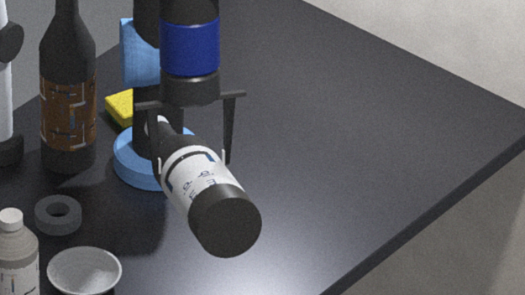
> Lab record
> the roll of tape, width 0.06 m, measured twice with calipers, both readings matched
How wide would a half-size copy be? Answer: 0.03 m
